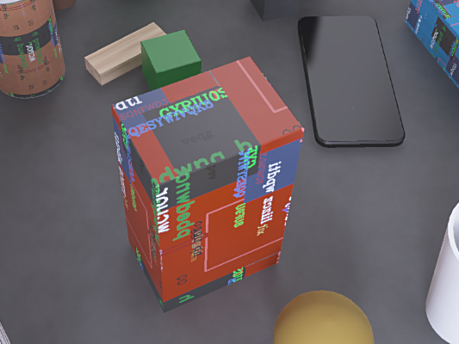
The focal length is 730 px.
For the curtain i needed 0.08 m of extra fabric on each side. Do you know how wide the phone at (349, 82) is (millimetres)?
79 millimeters
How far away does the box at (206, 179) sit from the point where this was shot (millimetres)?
428 millimeters
